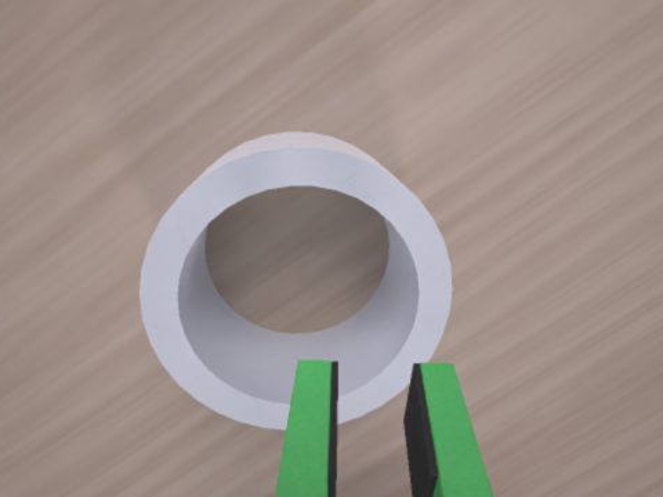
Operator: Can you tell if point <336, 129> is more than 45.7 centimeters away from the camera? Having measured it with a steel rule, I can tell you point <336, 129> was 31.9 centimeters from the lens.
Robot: No.
